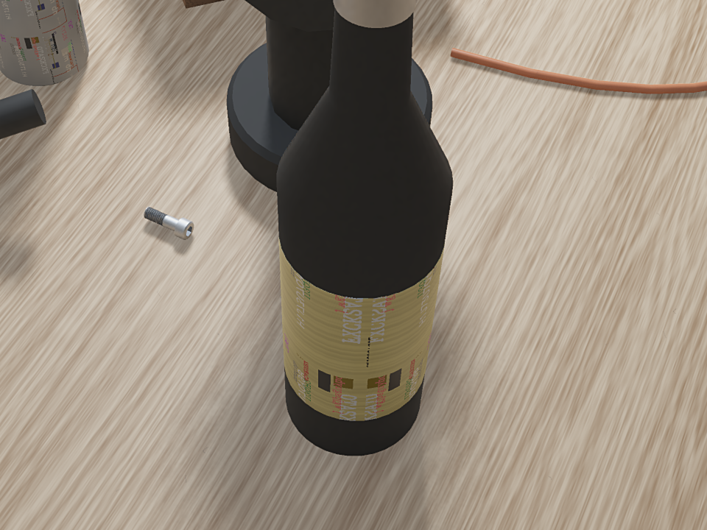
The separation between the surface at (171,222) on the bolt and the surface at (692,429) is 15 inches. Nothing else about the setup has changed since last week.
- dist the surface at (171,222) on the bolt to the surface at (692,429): 15 inches
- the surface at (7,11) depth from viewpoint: 32.4 inches
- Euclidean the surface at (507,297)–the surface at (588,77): 9.2 inches
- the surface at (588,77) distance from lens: 36.1 inches
